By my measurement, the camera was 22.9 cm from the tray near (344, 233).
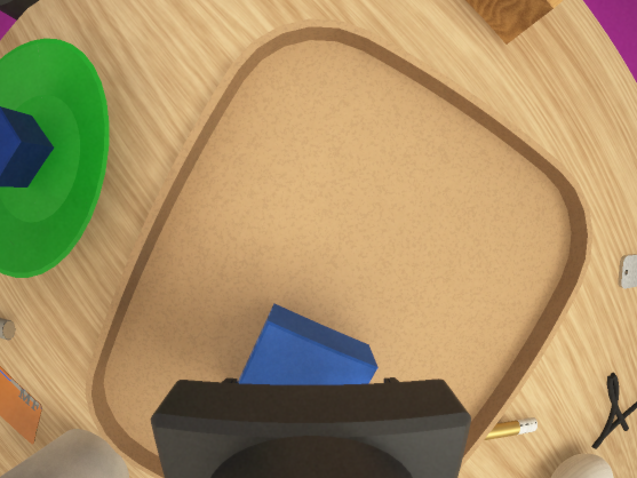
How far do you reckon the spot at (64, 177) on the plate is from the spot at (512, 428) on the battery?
It comes to 39.8 cm.
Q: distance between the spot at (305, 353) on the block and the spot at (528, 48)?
Straight line: 27.2 cm.
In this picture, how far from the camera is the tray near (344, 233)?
No need to estimate: it's 22.9 cm.
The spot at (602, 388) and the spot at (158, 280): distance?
I get 39.6 cm.
